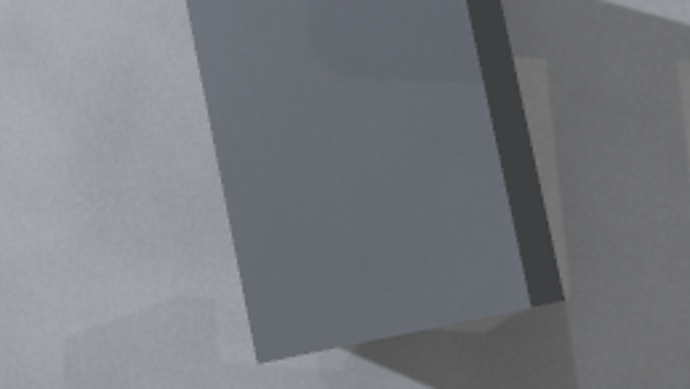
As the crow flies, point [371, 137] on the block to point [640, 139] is 2 inches.
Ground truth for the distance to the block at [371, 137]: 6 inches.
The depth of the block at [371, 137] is 6 inches.
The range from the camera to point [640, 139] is 7 inches.
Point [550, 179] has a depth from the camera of 7 inches.
